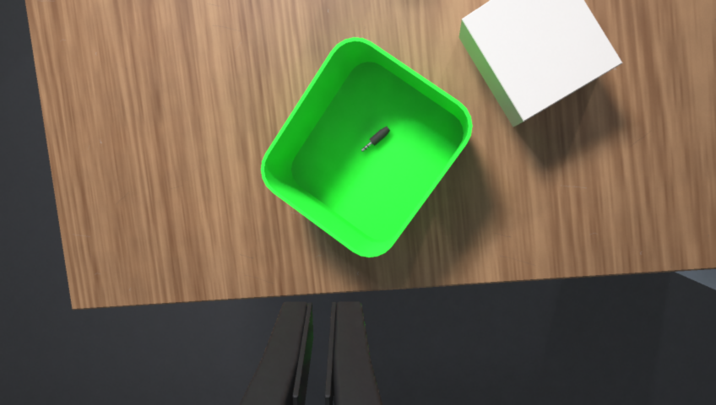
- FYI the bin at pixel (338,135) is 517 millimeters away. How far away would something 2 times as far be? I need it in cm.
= 103.4
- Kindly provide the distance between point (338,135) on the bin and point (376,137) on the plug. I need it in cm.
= 4.8
